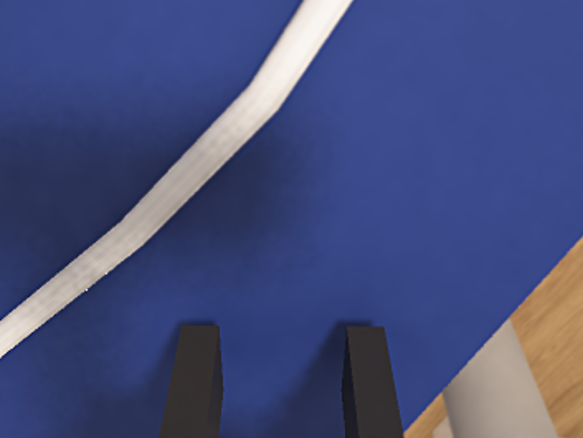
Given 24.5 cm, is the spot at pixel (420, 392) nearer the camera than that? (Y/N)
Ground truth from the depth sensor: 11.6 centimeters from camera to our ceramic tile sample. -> Y
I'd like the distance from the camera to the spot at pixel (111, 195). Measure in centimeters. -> 12 cm
